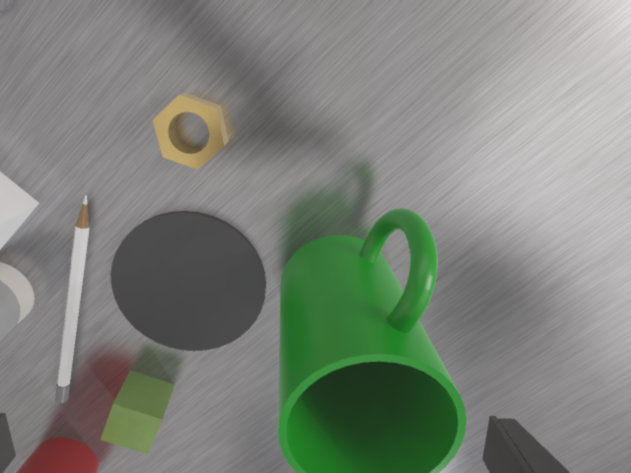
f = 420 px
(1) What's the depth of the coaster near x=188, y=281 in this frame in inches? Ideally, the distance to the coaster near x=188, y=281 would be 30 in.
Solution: 9.8
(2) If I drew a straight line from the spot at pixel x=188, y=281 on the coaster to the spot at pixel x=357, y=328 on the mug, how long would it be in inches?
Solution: 5
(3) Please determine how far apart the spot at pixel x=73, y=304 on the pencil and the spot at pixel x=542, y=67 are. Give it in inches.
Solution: 11.4
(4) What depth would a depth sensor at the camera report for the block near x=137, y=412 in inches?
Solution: 9.8
